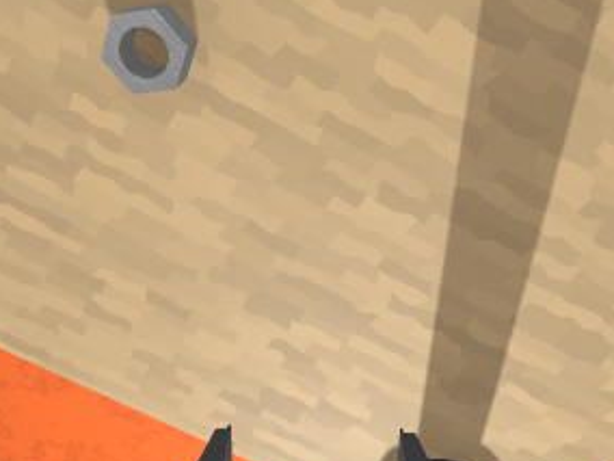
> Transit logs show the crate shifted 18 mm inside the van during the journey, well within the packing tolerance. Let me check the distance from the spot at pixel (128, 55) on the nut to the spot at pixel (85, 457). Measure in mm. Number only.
1449
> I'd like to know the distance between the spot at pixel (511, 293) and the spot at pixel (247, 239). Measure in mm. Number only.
160
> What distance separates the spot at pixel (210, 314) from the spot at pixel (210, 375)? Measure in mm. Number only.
52
